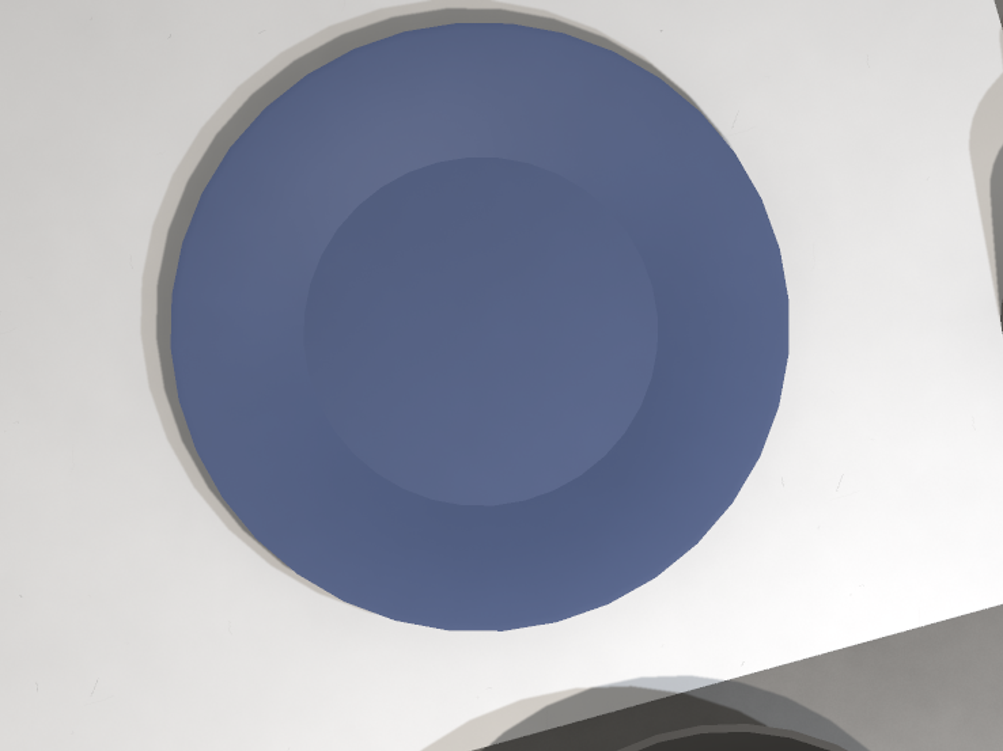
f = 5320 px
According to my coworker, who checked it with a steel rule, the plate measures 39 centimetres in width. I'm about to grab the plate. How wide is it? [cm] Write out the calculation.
Actual size = 39.0 cm, as given
So the width is 39.0 cm.
